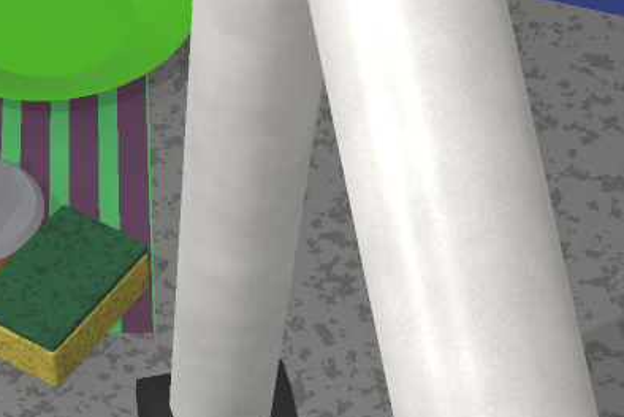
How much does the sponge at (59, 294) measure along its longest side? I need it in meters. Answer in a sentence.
I'd say 0.092 m.
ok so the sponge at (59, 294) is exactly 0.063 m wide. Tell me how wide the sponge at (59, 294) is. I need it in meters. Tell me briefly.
Based on your figure, 0.063 m.
